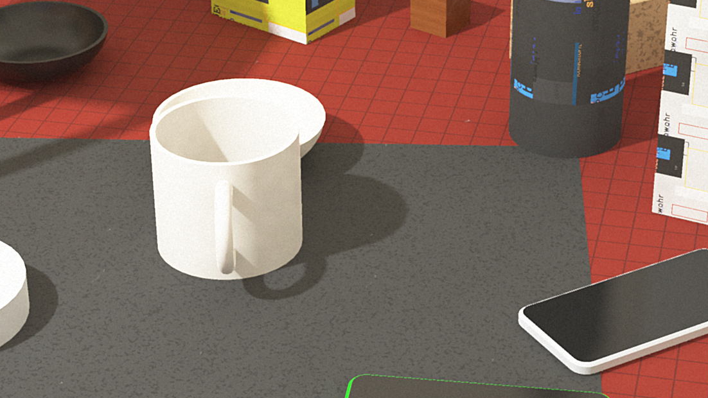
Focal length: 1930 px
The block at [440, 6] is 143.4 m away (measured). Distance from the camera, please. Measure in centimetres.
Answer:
I think there's been a mix-up: it looks like 143.4 centimetres, not 143.4 m.
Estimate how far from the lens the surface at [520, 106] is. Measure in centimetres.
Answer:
128.2 centimetres
